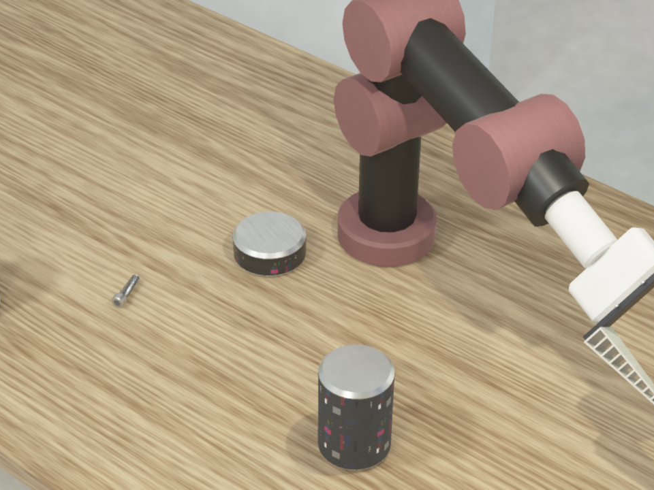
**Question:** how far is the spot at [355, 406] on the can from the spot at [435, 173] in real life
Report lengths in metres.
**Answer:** 0.52

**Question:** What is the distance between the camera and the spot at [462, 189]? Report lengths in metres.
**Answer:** 1.79

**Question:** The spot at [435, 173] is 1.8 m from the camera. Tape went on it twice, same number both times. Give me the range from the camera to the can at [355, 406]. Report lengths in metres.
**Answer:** 1.36

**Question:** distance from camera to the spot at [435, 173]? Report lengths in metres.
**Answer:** 1.8

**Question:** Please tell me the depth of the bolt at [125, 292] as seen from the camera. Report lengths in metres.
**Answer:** 1.61

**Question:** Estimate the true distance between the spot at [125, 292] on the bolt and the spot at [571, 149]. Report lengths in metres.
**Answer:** 0.53

